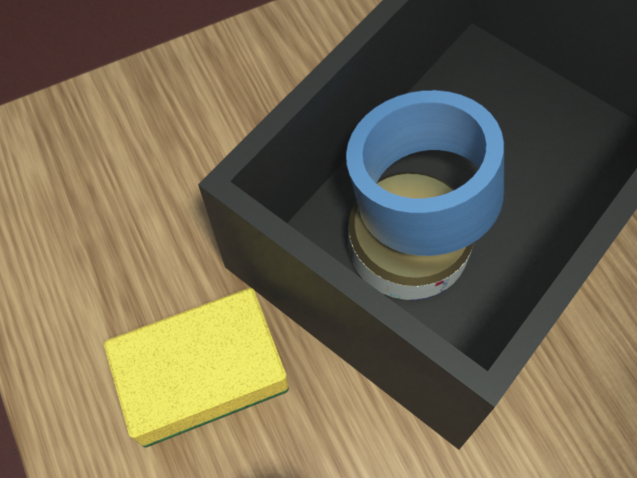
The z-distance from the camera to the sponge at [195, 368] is 47.6 centimeters.
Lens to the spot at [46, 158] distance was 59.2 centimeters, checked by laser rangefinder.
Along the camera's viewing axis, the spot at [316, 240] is 55.5 centimeters out.
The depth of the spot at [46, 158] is 59.2 centimeters.
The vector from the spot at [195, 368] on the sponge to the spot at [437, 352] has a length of 16.4 centimeters.
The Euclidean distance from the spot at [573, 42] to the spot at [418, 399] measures 29.9 centimeters.
